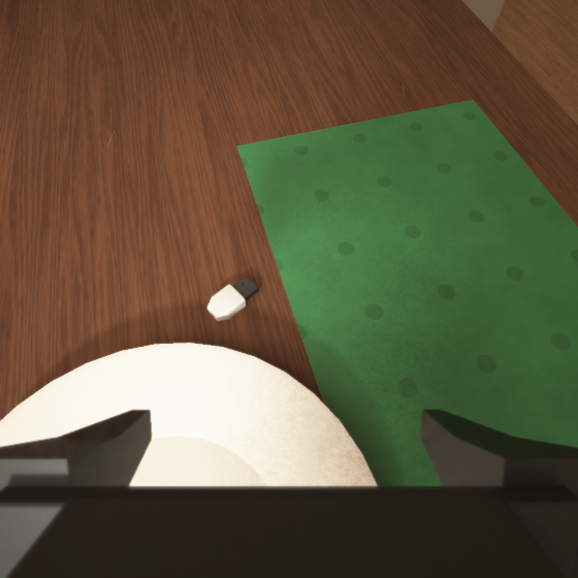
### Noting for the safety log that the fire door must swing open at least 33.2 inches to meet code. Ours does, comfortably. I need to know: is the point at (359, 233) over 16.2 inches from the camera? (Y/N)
N.

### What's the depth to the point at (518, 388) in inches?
About 8.9 inches from the camera.

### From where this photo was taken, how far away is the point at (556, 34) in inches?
About 69.7 inches from the camera.

